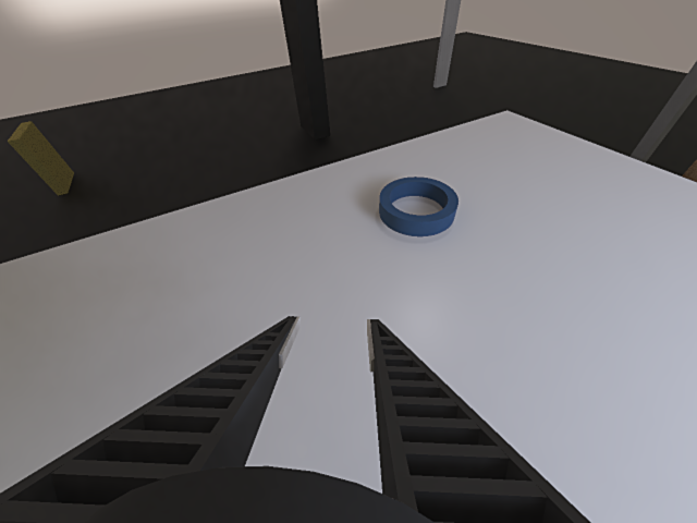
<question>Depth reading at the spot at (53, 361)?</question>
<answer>roughly 273 millimetres</answer>
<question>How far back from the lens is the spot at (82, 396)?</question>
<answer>roughly 249 millimetres</answer>
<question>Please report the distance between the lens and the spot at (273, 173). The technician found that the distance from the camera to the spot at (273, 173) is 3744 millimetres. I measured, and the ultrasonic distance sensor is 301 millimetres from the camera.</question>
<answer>3744 millimetres</answer>
